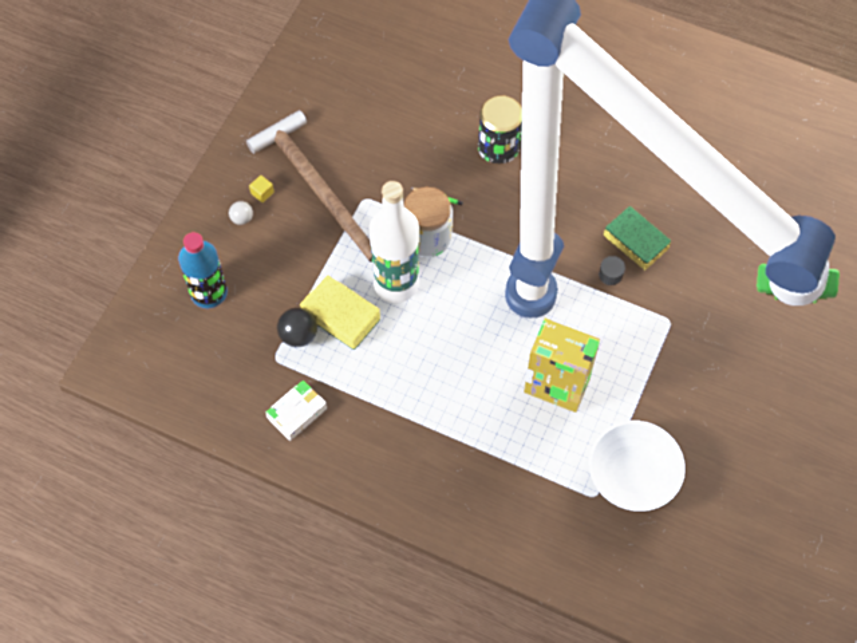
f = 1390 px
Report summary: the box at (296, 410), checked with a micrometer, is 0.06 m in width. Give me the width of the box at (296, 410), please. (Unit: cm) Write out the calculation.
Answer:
Physical size ≈ 6.0 cm (your figure)
No estimate is needed, so the answer is 6.0 cm.
